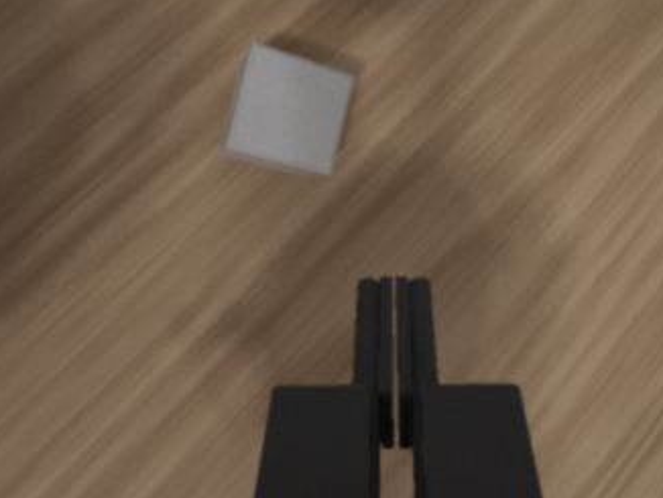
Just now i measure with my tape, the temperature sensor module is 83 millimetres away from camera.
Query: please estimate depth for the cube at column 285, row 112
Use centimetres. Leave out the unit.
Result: 12.7
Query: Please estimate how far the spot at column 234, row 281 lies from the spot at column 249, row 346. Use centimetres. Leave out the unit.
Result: 1.8
